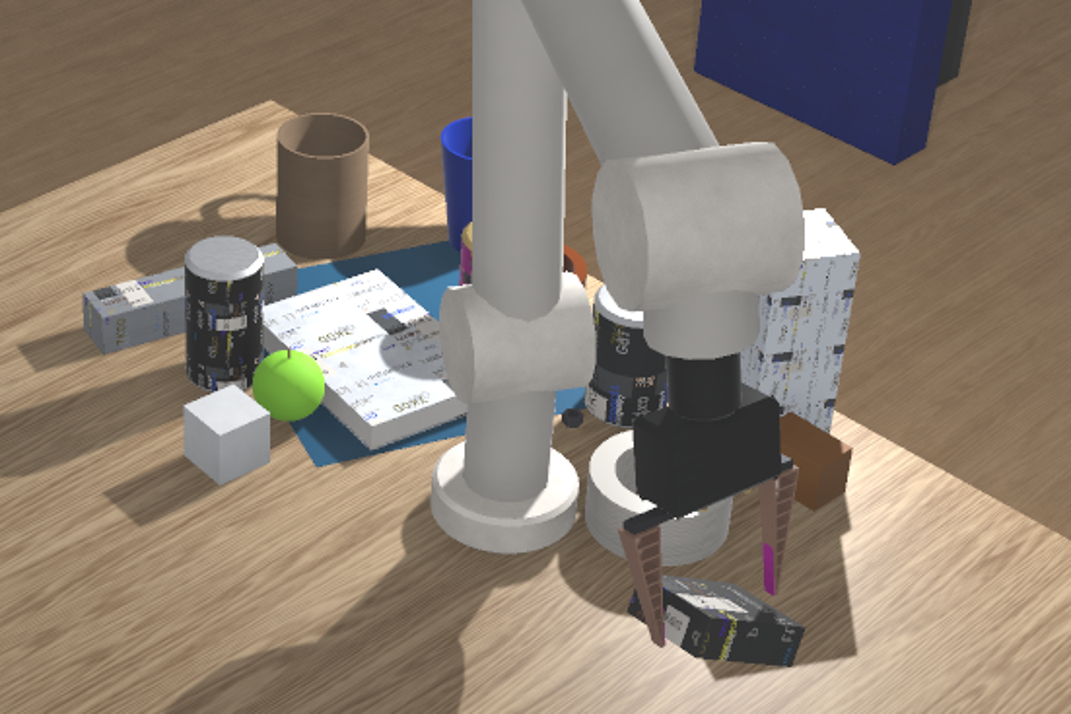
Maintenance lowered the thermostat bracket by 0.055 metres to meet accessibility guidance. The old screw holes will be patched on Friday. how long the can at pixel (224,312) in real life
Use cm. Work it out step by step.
Distance from the camera ≈ 200.1 cm
Edges: (224, 236), (224, 386)
Size in the image = 386 - 236 = 150 px
Focal length ≈ 2370 px
Real size = distance from the camera × size in the image / focal length = 200.1 × 150 / 2370 = 12.7 cm
